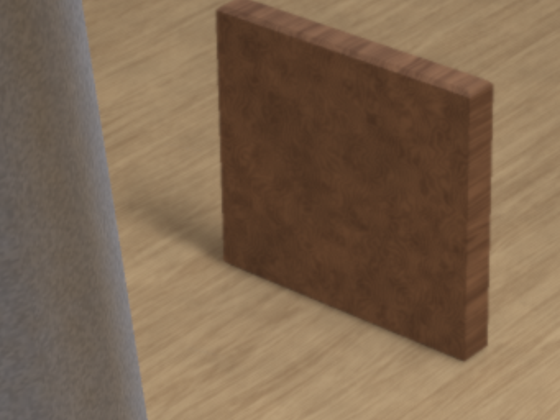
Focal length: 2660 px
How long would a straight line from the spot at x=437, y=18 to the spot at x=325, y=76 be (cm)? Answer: 63.9
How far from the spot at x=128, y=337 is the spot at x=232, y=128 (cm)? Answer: 193.8
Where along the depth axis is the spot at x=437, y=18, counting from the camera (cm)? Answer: 279.7
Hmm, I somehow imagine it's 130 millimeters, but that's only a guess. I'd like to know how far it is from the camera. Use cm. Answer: 279.7
